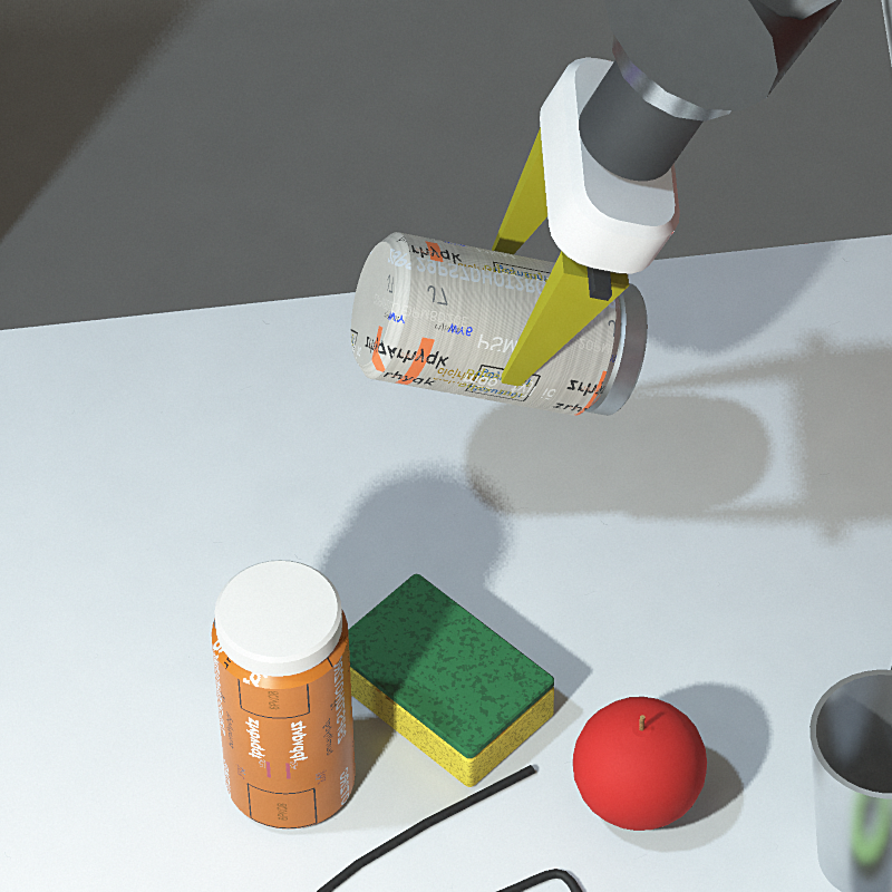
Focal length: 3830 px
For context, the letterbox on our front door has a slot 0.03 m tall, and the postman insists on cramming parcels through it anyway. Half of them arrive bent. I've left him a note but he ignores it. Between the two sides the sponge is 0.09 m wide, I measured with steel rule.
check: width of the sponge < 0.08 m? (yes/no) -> No.
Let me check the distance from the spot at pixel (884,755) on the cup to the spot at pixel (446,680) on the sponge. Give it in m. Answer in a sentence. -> A straight line from the spot at pixel (884,755) on the cup to the spot at pixel (446,680) on the sponge would be 0.29 m long.
